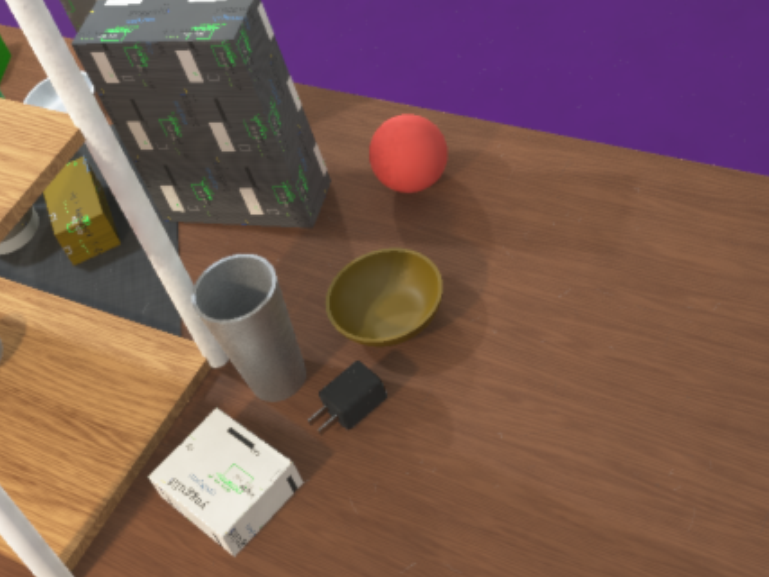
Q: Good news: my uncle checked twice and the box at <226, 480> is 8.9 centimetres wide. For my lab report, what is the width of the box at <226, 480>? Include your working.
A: True size = 8.9 cm, as given
No estimate is needed, so the answer is 8.9 cm.
